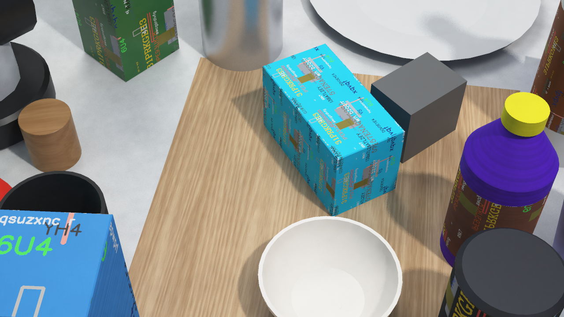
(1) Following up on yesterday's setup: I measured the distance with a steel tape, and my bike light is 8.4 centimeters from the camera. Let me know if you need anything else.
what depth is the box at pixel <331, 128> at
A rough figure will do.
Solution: 63 centimeters.
